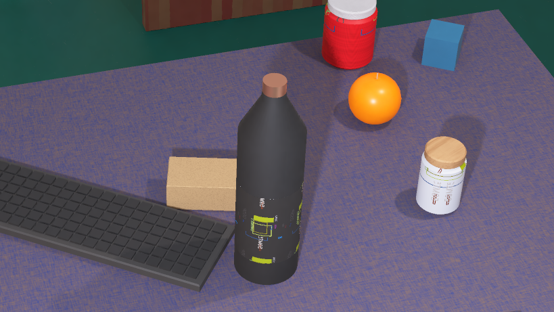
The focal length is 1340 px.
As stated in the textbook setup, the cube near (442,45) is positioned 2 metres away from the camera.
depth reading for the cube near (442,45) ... 2 metres
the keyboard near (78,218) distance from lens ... 1.71 metres
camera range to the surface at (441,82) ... 2 metres
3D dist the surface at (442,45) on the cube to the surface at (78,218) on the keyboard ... 0.63 metres
